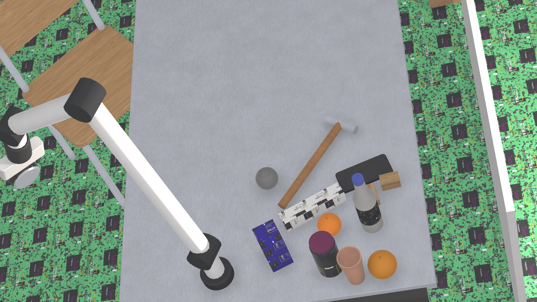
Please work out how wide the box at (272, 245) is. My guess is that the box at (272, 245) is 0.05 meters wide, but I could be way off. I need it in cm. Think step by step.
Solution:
Depth ≈ 289.5 cm
Opposite edges: (262, 250), (283, 240)
Size in pixels = √((283 - 262)² + (250 - 240)²) = 23 px
Focal length ≈ 1090 px
Actual size = depth × size in pixels / focal length = 289.5 × 23 / 1090 = 6.1 cm
